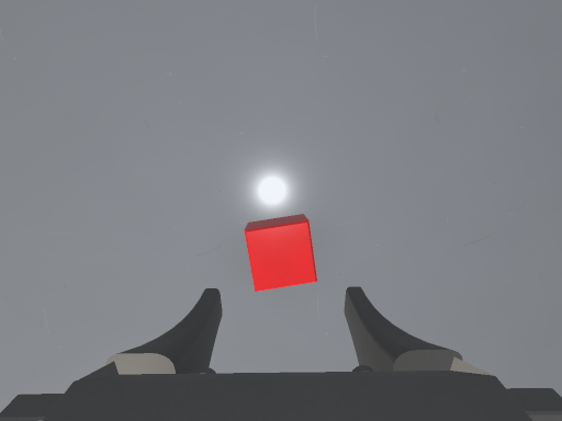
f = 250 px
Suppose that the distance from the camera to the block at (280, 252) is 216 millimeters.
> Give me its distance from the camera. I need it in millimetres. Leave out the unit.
216
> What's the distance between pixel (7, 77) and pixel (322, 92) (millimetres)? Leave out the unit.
292
